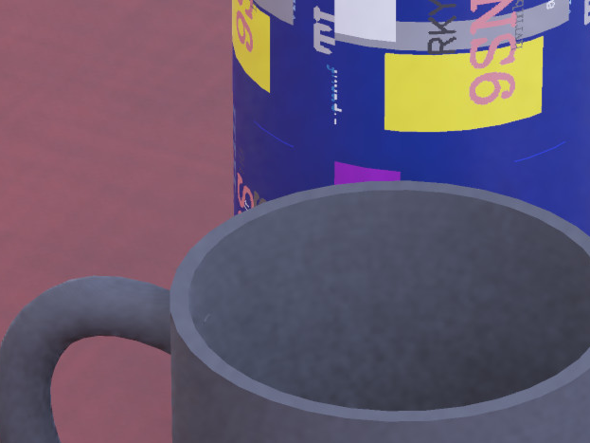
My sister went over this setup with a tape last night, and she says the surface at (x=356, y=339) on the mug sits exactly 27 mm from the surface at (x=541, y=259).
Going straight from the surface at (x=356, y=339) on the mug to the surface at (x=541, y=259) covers 27 mm.
